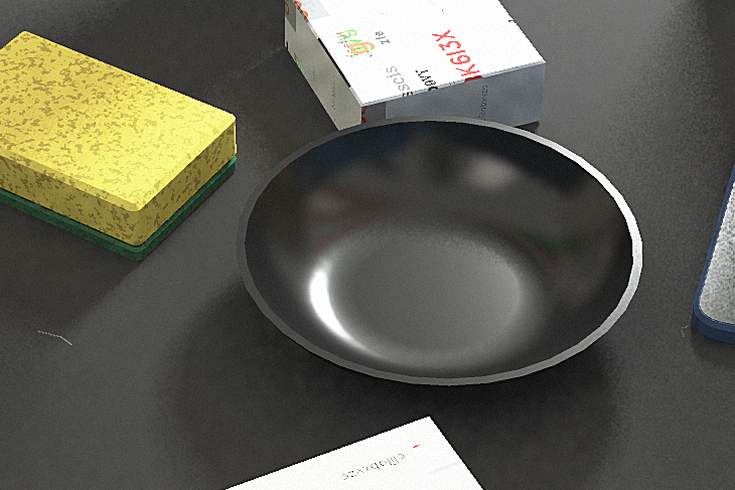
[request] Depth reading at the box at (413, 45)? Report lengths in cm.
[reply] Roughly 84 cm.
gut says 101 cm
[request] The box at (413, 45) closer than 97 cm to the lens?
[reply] Yes.
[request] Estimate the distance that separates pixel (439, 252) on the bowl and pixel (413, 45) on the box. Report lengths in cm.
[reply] Roughly 9 cm.
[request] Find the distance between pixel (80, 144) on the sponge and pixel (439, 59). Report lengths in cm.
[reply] Roughly 13 cm.
